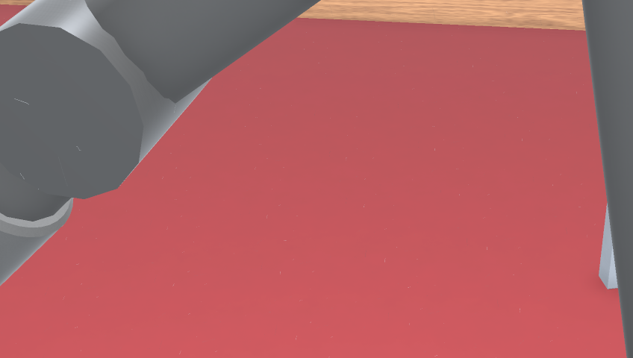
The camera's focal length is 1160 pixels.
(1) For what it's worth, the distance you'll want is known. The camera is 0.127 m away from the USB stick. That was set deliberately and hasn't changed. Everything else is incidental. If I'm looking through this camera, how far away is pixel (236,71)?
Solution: 3.004 m
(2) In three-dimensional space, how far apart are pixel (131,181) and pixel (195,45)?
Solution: 2.142 m
